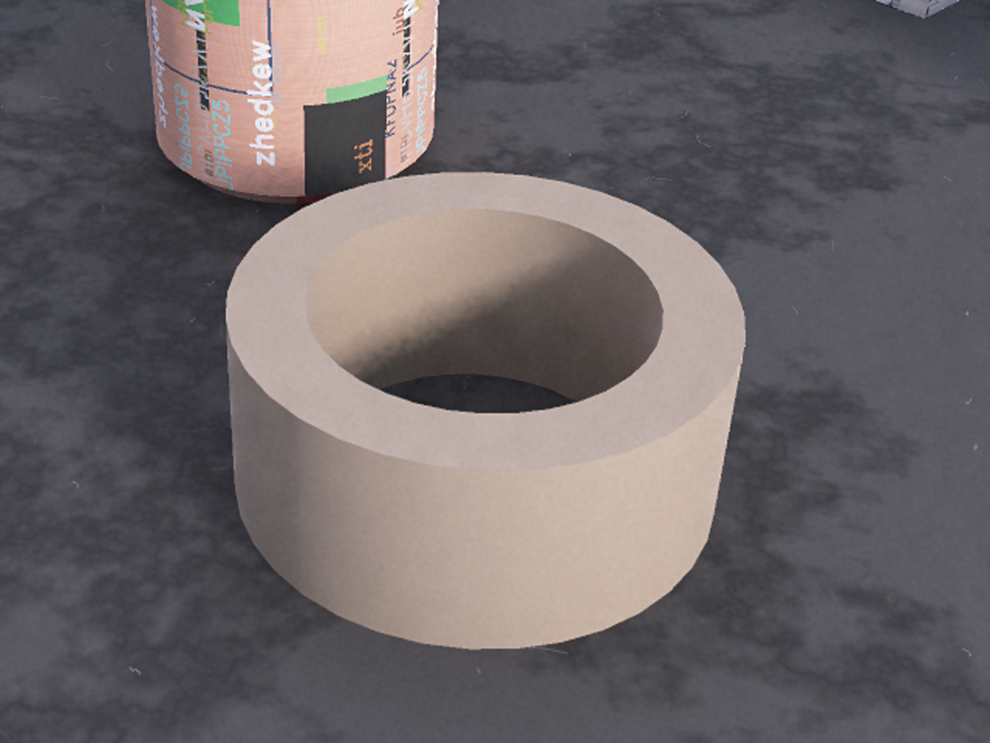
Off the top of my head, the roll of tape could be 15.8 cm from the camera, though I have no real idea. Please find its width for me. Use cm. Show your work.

Distance from the camera: about 33.5 cm
Opposite edges: (231, 410), (732, 410)
Apparent size = 732 - 231 = 501 px
Focal length: about 1620 px
Real size = distance from the camera * apparent size / focal length = 33.5 * 501 / 1620 = 10.4 cm
